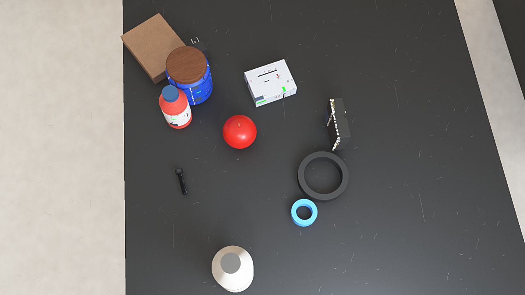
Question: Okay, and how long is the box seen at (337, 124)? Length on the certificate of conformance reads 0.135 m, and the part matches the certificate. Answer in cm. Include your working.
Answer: Actual size ≈ 13.5 cm (as stated)
So the length is 13.5 cm.
